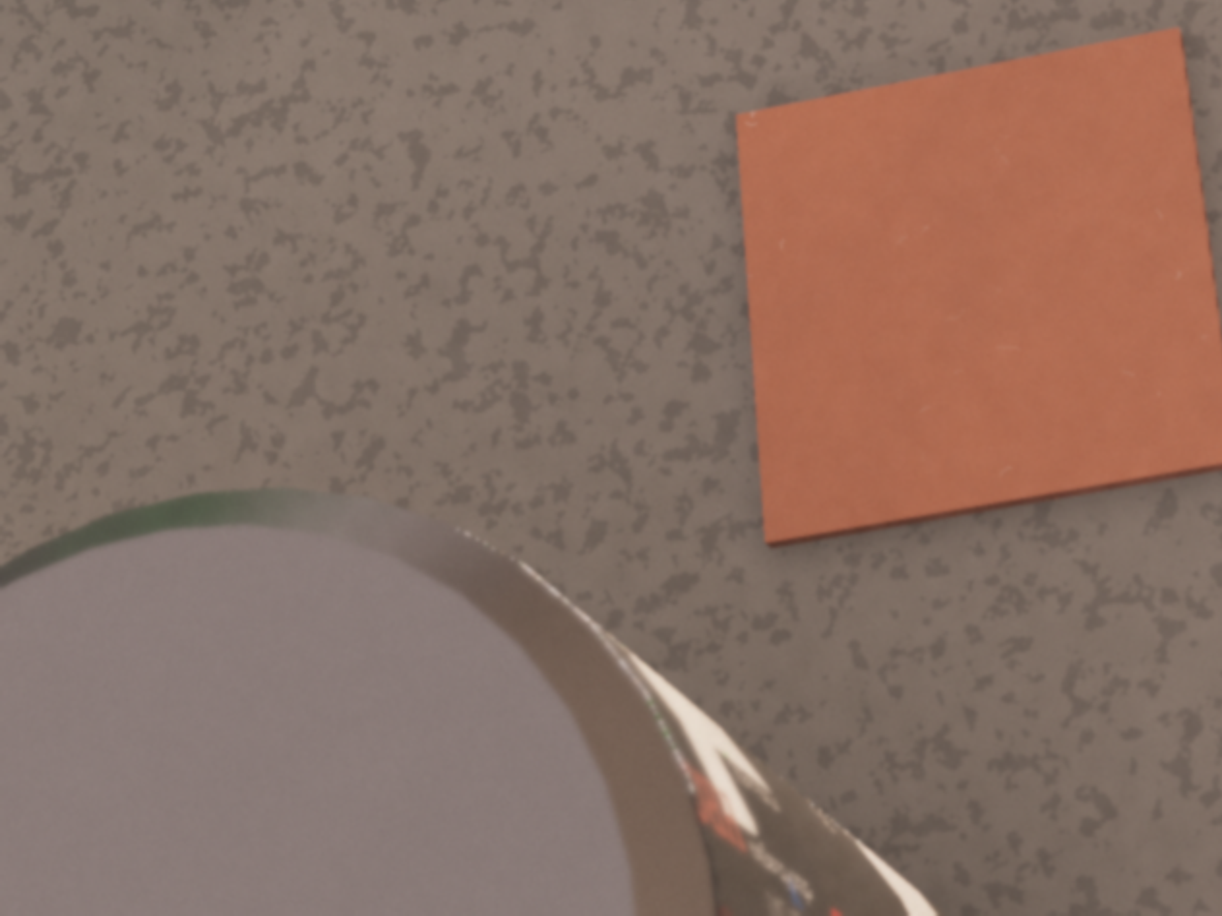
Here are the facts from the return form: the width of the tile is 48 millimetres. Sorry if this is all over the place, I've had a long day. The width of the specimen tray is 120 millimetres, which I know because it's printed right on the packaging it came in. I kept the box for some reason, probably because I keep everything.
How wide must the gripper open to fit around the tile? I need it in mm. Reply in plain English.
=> In reality, the tile is 48 millimetres wide.
